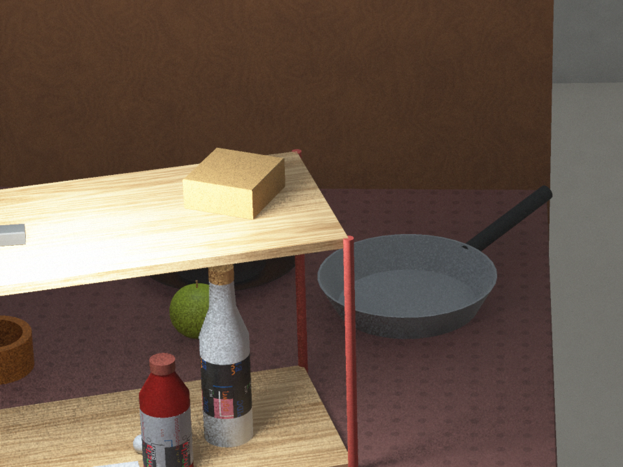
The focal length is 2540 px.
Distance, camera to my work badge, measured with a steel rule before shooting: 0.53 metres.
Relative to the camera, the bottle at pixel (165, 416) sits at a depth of 2.96 metres.
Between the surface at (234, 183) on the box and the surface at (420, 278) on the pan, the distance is 0.58 metres.
